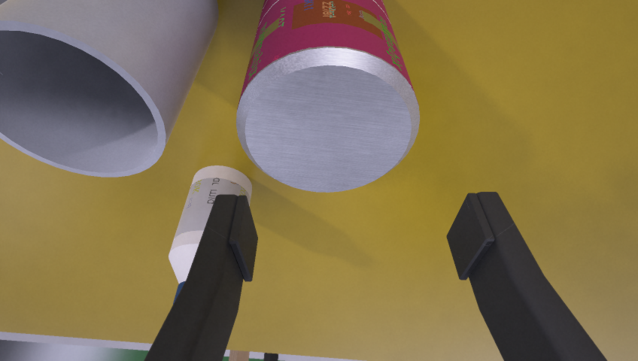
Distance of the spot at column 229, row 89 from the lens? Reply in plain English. 9.5 inches, roughly.
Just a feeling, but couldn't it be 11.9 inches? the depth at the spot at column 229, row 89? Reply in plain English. Roughly 9.5 inches.
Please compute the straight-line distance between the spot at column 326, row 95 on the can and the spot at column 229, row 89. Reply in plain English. The distance is about 5.8 inches.
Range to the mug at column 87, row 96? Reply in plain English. Around 6.6 inches.
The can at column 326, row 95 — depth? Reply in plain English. The depth is 4.6 inches.
